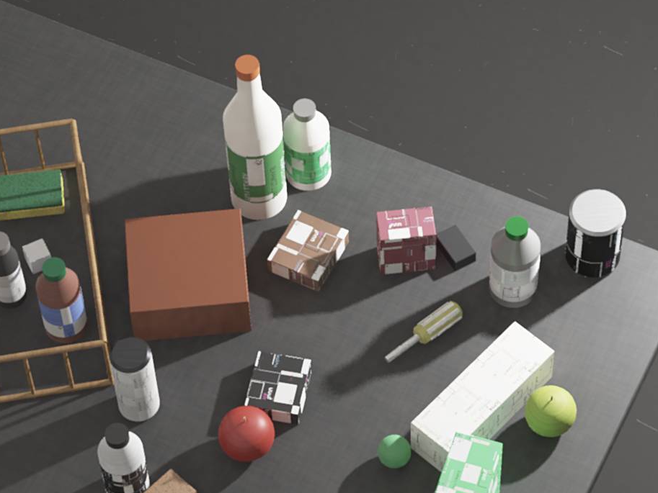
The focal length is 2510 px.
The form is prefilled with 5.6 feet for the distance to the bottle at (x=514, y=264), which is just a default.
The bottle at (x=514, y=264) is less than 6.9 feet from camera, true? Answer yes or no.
No.
